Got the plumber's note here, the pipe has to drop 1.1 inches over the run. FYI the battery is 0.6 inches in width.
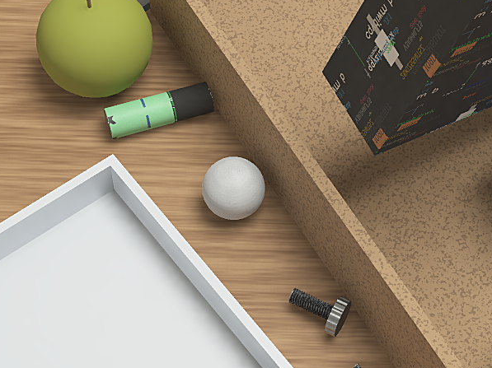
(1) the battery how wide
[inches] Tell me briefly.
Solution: 0.6 inches, going by the figure you gave.
